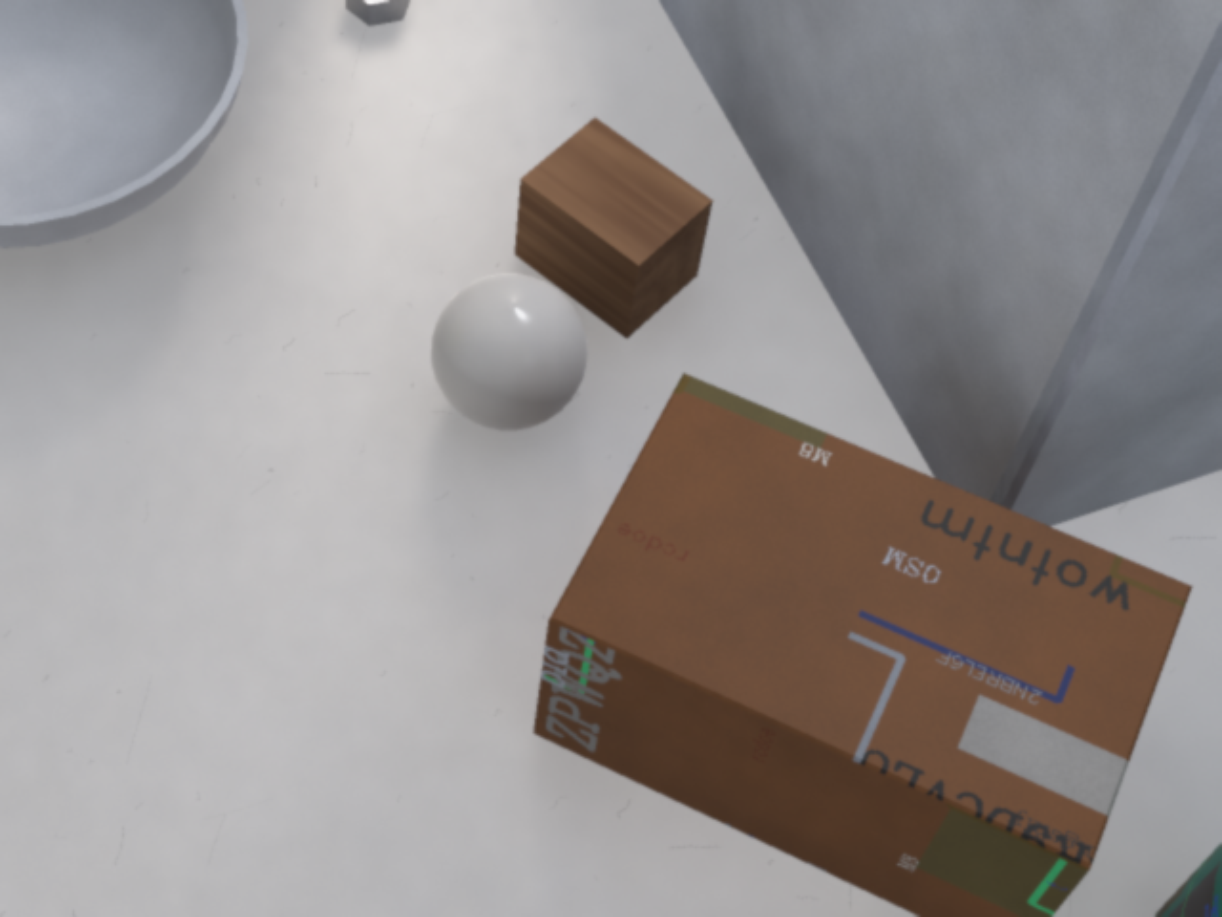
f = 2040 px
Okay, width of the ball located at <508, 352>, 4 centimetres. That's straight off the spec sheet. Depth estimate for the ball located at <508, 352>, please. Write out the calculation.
True span = 4.0 cm (given)
Opposite edges: (432, 351), (587, 351)
Span in the image = 587 − 432 = 155 px
Depth = focal length × true span / span in the image = 2040 × 4.0 / 155 = 52.6 cm
